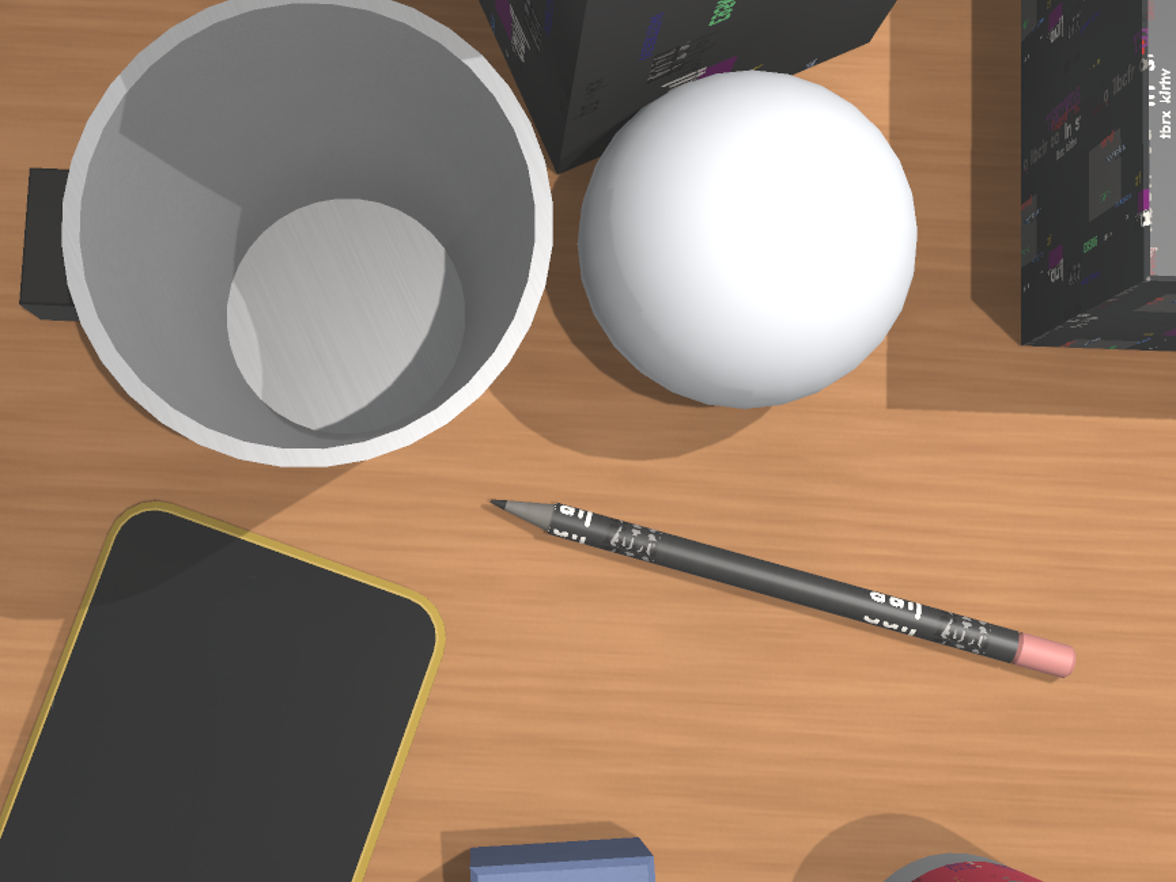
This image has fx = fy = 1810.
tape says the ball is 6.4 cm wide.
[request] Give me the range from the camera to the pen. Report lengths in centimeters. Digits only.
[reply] 37.8
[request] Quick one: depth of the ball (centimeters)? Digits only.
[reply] 32.7
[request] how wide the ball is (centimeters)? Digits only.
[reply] 6.4
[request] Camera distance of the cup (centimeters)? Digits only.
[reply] 39.1
